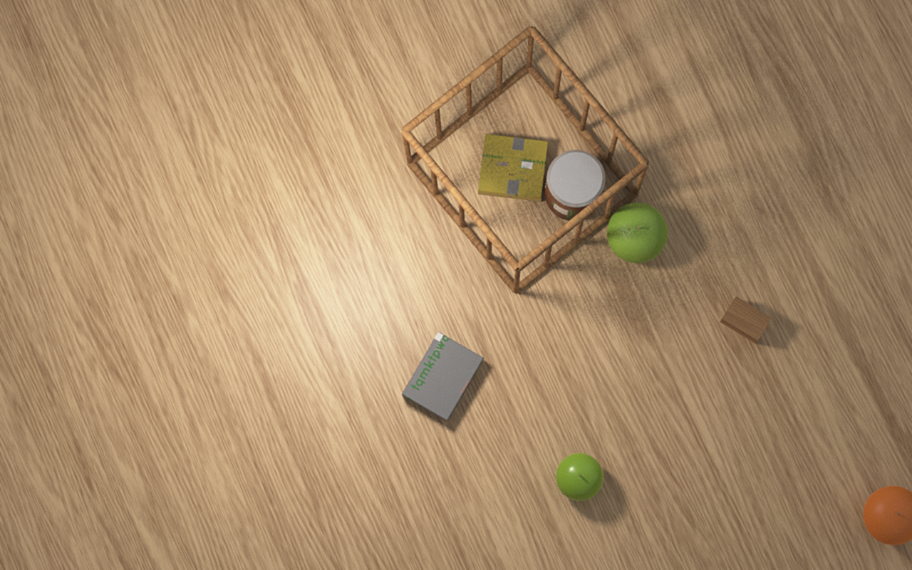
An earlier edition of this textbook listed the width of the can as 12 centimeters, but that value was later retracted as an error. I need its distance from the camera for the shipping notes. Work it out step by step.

Real size ≈ 8.7 cm
Edge pixels: (546, 201), (598, 160)
Size in the image = √((598 − 546)² + (201 − 160)²) = 66 px
Focal length ≈ 2230 px
Depth = focal length × real size / size in the image = 2230 × 8.7 / 66 = 294.0 cm
